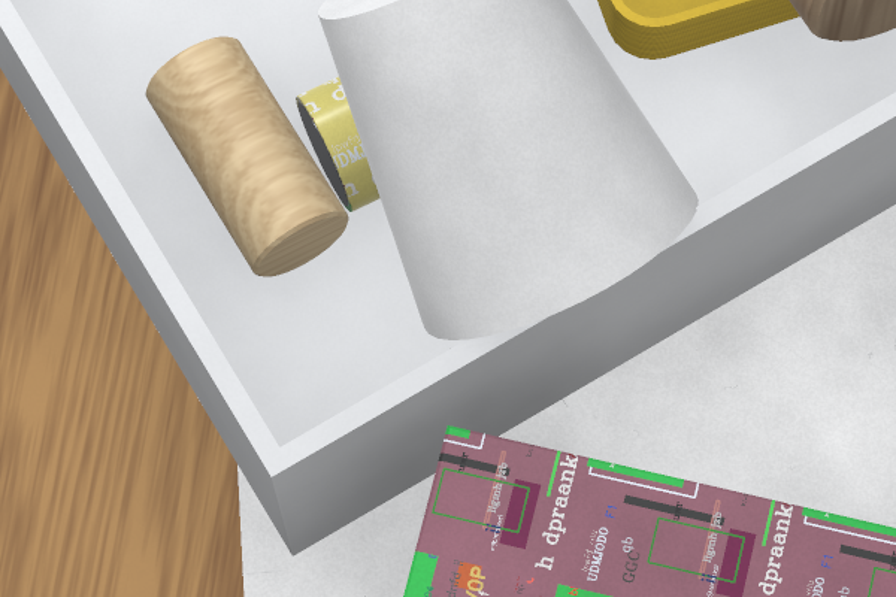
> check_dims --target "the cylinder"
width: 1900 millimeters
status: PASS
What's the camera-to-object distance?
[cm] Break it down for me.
1900 millimeters can't be right, so I'll go by the picture.
Real span ~ 2.8 cm
Edges: (200, 183), (293, 126)
Apparent span = sqrt((293 - 200)**2 + (183 - 126)**2) = 109 px
Focal length ~ 3640 px
Distance from the camera = focal length * real span / apparent span = 3640 * 2.8 / 109 = 93.5 cm
